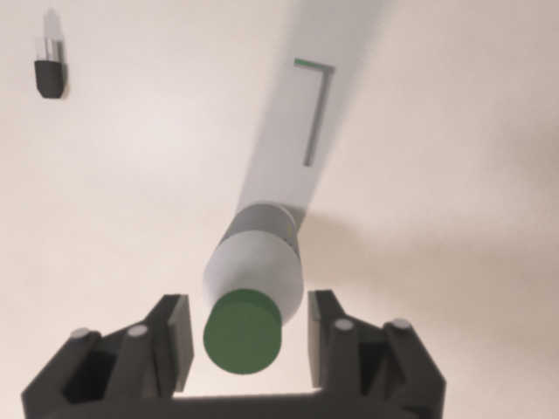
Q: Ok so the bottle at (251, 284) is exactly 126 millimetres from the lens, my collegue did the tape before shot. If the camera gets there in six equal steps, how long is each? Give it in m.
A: 0.021
